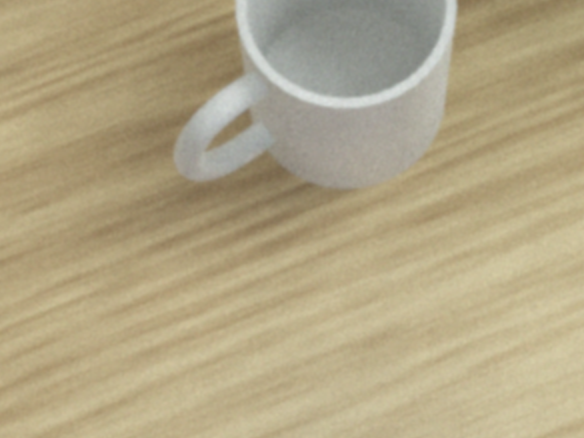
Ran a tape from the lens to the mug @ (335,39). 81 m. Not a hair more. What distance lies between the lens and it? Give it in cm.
I think there's been a mix-up: it looks like 80.7 centimeters, not 81 m.
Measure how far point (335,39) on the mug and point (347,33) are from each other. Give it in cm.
About 0.5 centimeters.
